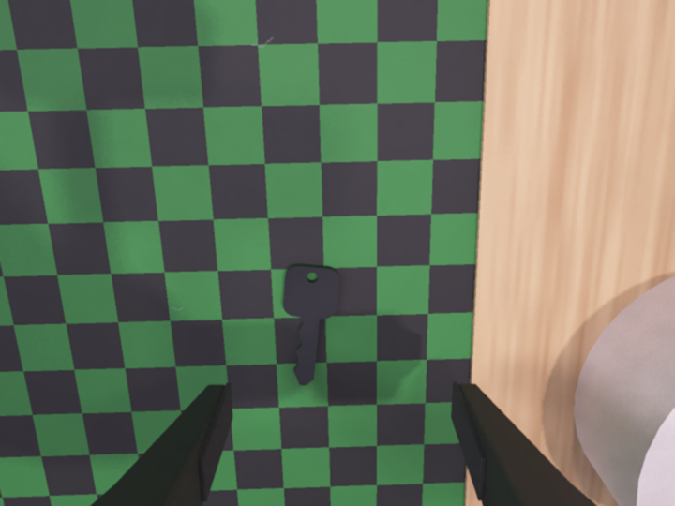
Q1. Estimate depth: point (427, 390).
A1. 226 mm.

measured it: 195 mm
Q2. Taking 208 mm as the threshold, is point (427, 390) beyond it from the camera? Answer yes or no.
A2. No.

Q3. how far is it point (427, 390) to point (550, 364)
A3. 40 mm.

